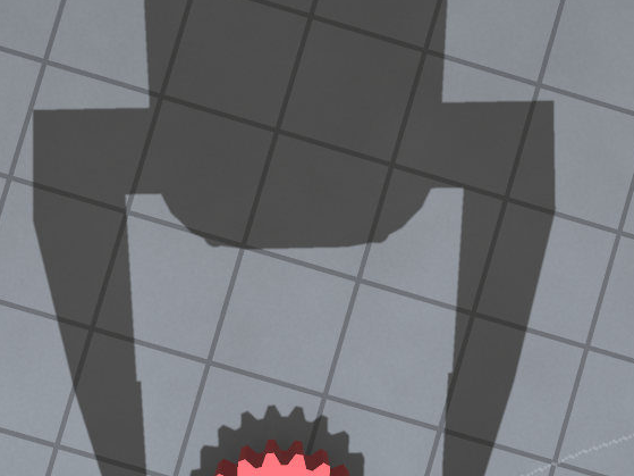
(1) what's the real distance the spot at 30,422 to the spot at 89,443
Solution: Measured in 3D, the distance from the spot at 30,422 to the spot at 89,443 is 0.6 inches.
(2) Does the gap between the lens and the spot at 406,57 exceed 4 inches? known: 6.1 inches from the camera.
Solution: yep
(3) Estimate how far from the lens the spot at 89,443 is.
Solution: In camera coordinates, the spot at 89,443 has a depth of 5.8 inches.
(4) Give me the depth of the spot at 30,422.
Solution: The camera sees the spot at 30,422 at a depth of 5.8 inches.
